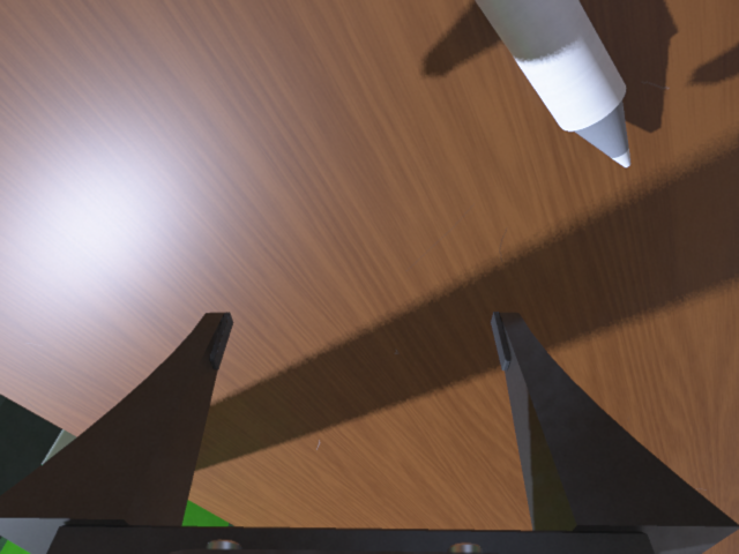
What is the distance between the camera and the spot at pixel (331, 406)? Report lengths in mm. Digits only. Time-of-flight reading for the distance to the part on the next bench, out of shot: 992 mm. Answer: 250
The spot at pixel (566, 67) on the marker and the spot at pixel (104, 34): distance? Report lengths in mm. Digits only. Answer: 125
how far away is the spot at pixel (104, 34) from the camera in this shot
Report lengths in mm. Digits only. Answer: 127
